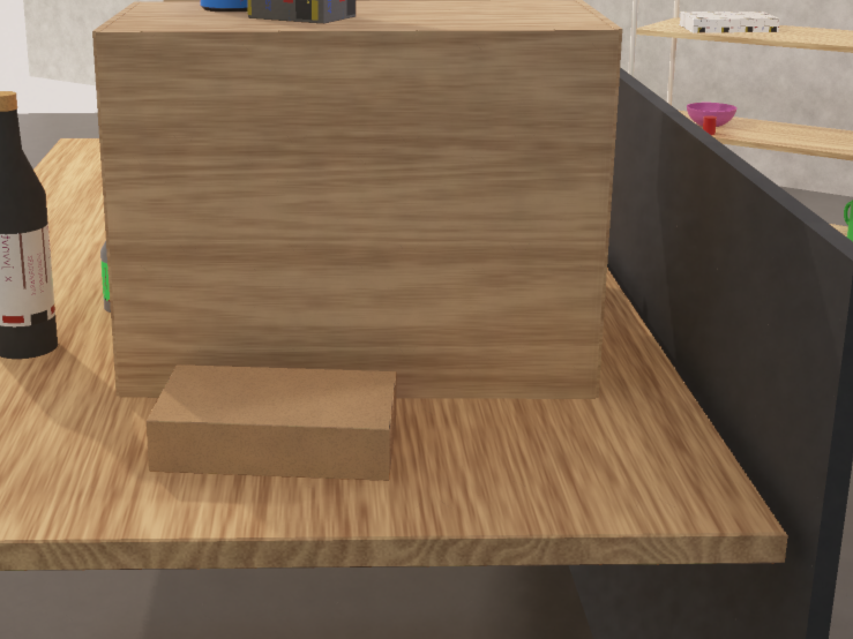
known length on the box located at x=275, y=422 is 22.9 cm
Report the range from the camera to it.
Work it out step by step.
Actual size ≈ 22.9 cm (as stated)
Edges: (149, 416), (394, 426)
Size in pixels = √((394 - 149)² + (426 - 416)²) = 245 px
Focal length ≈ 1280 px
Distance from the camera = focal length · actual size / size in pixels = 1280 · 22.9 / 245 = 119.6 cm
